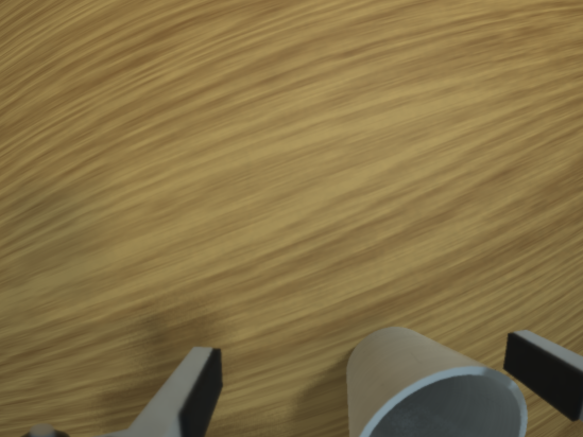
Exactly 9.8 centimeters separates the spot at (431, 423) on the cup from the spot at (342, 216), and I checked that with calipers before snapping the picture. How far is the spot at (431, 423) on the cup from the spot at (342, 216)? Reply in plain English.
From the spot at (431, 423) on the cup to the spot at (342, 216) it is 9.8 centimeters.
